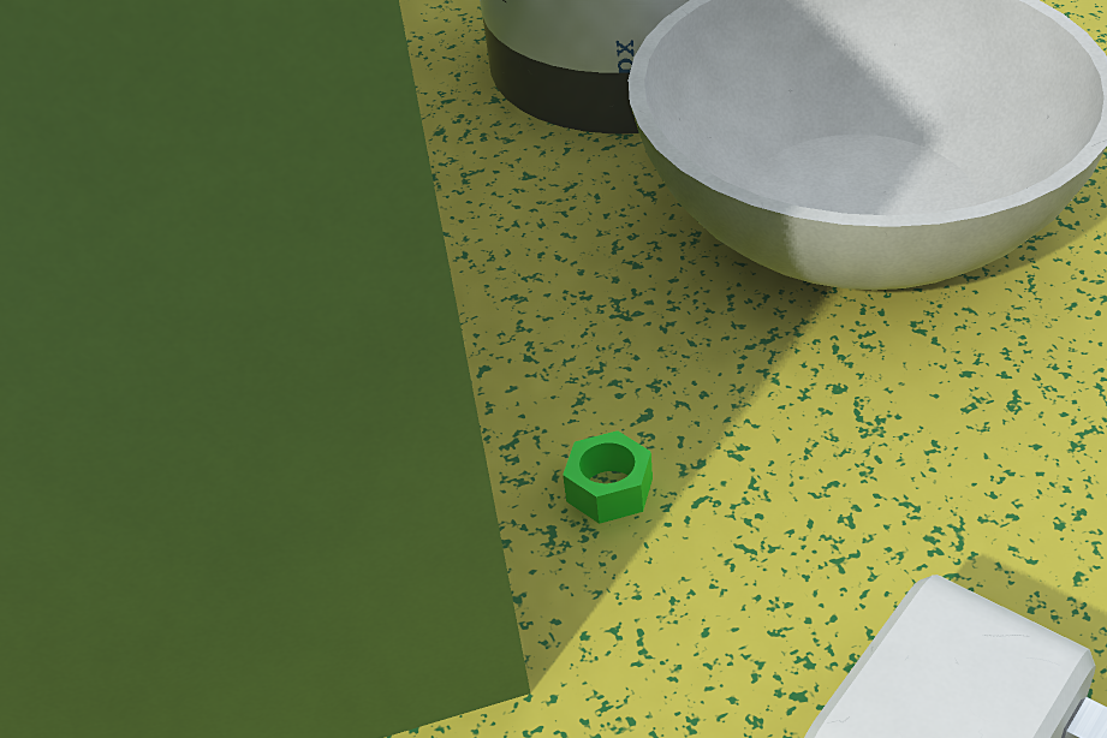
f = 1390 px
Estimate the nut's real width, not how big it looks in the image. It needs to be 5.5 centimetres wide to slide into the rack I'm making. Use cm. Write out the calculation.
Distance from the camera ≈ 22.1 cm
Edge pixels: (565, 487), (650, 466)
Apparent size = sqrt((650 - 565)^2 + (487 - 466)^2) = 88 px
True size = distance from the camera * apparent size / focal length = 22.1 * 88 / 1390 = 1.4 cm
